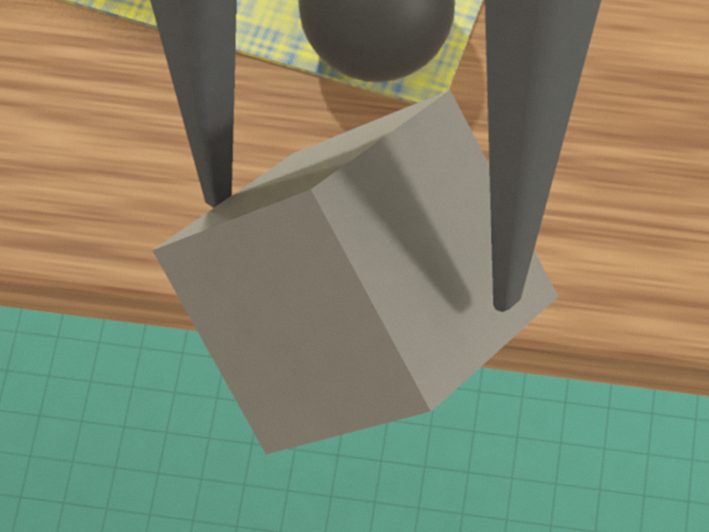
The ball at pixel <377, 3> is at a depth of 740 mm.
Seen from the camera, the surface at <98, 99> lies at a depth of 790 mm.
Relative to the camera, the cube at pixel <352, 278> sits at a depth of 417 mm.
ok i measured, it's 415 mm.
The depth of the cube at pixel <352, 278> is 415 mm.
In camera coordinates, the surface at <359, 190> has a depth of 420 mm.
